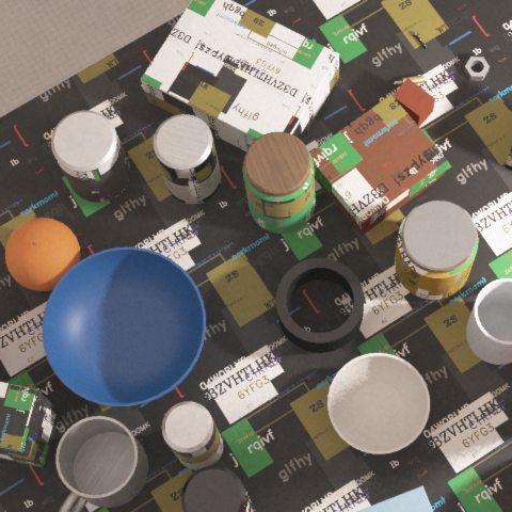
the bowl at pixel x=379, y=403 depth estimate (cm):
149
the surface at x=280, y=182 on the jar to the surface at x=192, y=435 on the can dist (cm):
29
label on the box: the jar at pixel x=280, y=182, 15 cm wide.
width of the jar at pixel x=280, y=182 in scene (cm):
15
